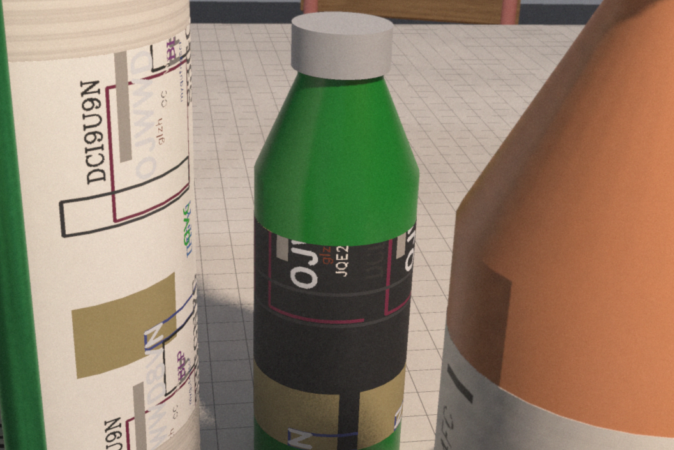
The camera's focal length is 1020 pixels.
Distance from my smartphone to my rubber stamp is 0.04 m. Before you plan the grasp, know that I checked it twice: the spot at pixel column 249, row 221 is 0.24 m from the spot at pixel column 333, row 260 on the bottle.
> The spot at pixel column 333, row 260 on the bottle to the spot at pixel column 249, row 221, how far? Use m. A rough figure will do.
0.24 m
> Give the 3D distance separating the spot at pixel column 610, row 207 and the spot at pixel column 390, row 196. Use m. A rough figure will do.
Roughly 0.15 m
